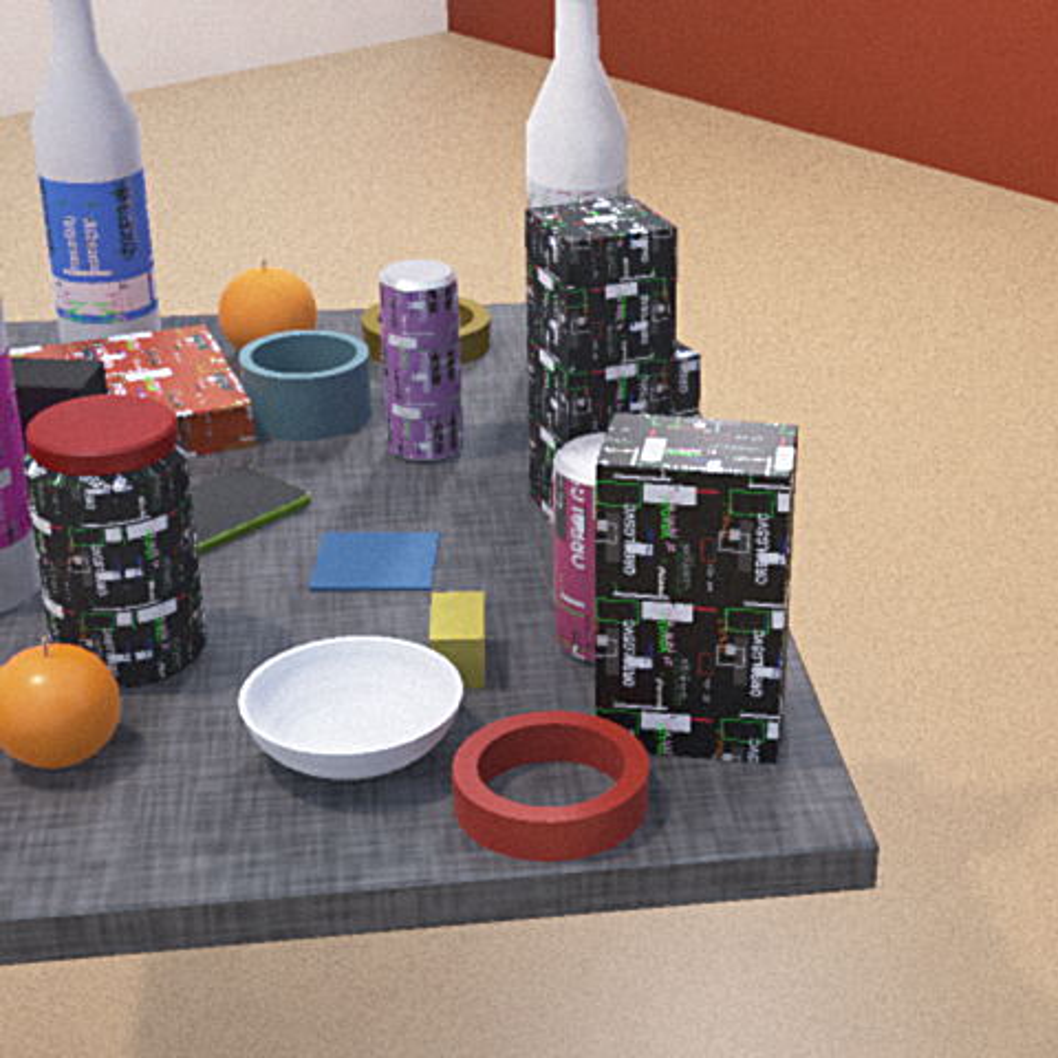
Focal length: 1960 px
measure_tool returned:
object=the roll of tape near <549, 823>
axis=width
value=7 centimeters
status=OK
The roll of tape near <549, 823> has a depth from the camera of 70 centimeters.
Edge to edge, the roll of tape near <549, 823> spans 7 centimeters.
